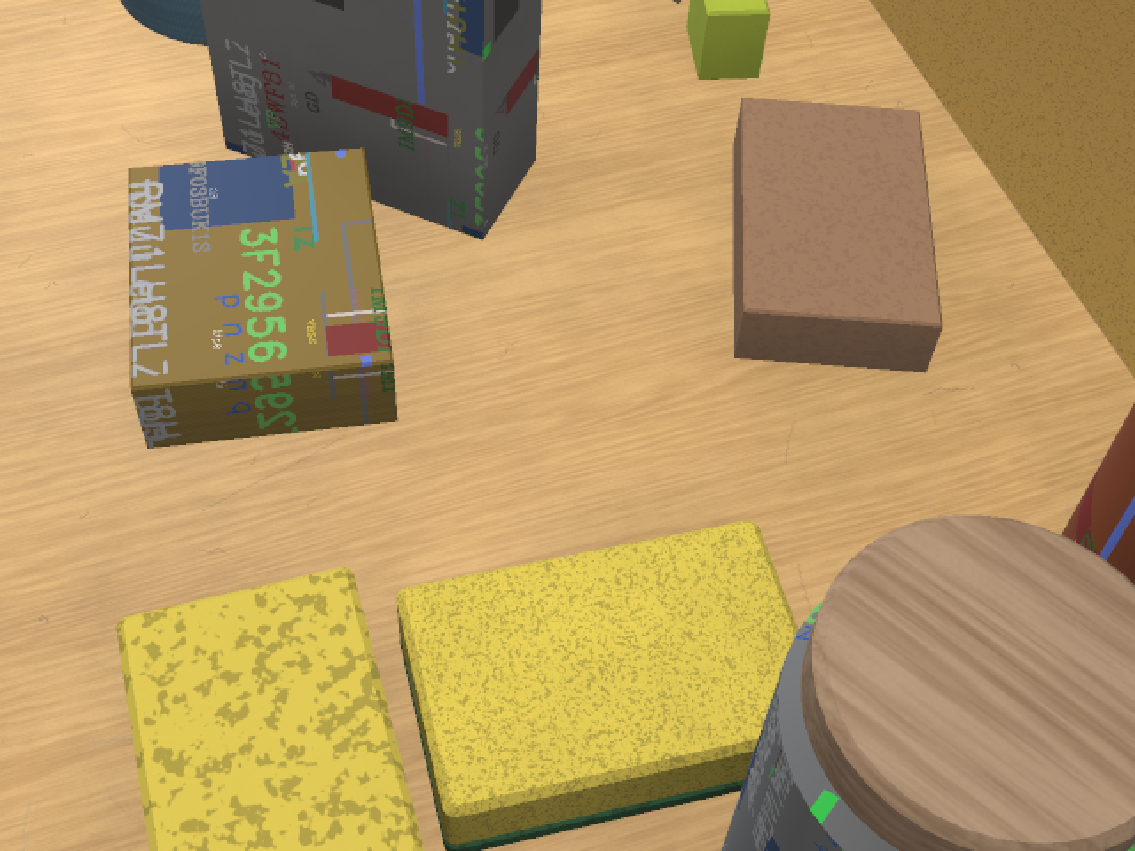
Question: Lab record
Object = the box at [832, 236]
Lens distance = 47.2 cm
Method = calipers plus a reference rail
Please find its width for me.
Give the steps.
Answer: Distance from the camera ≈ 47.2 cm (as stated)
Opposite edges: (735, 235), (932, 234)
Apparent size = √((932 − 735)² + (235 − 234)²) = 197 px
Focal length ≈ 1560 px
True size = distance from the camera × apparent size ÷ focal length = 47.2 × 197 ÷ 1560 = 6.0 cm
